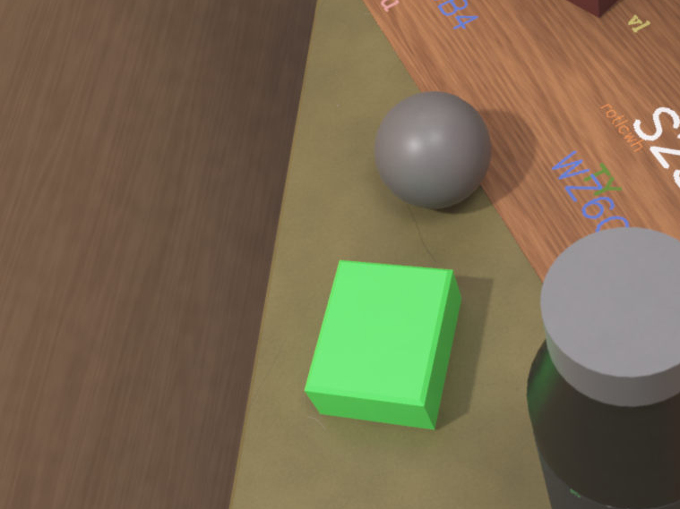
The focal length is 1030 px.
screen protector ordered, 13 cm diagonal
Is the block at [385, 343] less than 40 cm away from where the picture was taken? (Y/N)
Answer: Y.
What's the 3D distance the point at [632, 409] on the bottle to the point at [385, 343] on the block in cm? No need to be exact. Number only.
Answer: 13
